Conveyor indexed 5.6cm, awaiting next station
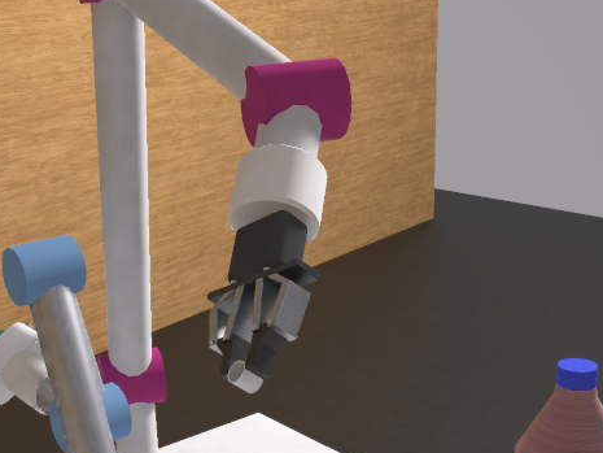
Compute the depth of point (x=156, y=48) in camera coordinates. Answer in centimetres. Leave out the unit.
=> 423.4
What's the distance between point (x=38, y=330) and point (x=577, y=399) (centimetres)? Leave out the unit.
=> 48.2
